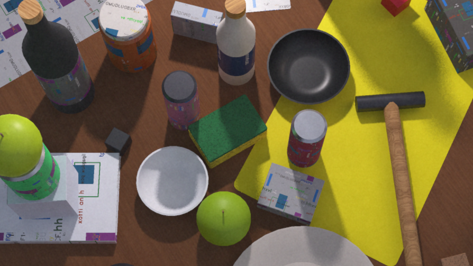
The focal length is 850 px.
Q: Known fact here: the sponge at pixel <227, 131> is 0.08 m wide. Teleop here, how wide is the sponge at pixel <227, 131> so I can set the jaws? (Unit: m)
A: 0.08
